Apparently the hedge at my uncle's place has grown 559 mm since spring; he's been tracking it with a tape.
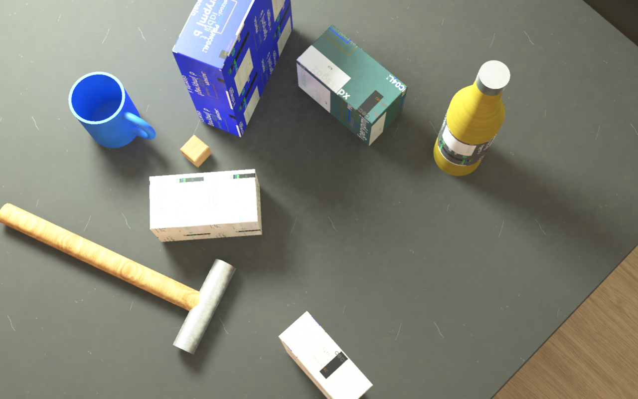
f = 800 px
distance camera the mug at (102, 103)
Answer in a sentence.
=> Along the camera's viewing axis, the mug at (102, 103) is 1018 mm out.
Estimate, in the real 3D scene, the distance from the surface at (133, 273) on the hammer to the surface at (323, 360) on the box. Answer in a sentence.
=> The surface at (133, 273) on the hammer and the surface at (323, 360) on the box are 292 mm apart.
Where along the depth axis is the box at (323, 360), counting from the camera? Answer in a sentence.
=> Seen from the camera, the box at (323, 360) lies at a depth of 758 mm.
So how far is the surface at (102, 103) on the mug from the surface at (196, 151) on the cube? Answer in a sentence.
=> A string stretched from the surface at (102, 103) on the mug to the surface at (196, 151) on the cube would measure 145 mm.
